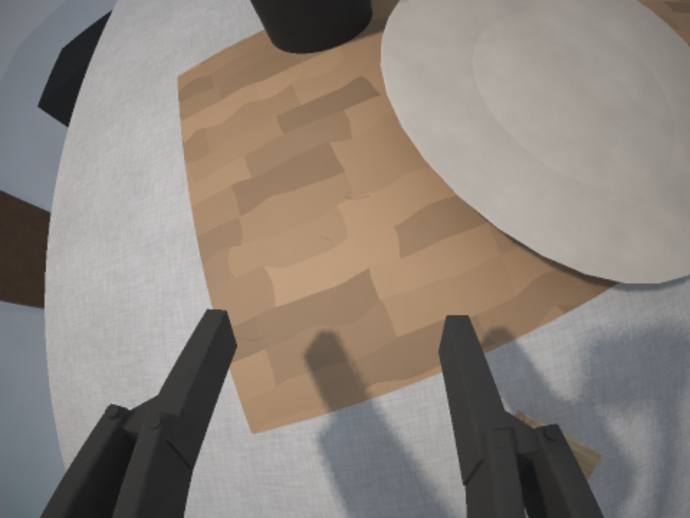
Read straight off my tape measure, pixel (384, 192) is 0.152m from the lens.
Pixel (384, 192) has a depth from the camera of 0.152m.
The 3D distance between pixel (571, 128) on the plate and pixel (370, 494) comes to 0.195m.
